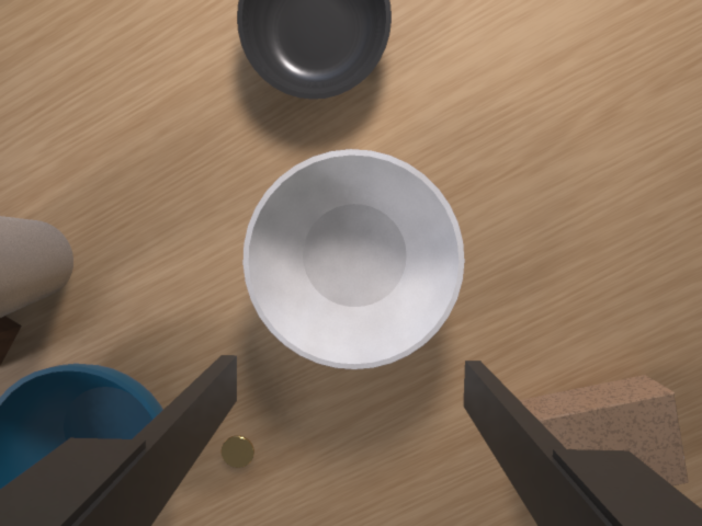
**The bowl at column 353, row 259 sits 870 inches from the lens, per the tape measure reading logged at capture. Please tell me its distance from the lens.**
About 11 inches, going by the photo. Is 870 inches a typo?

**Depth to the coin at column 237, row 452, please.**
12 inches

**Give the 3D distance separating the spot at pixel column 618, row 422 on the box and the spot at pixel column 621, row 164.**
6 inches

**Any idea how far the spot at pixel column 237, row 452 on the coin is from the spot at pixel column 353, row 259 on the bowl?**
6 inches

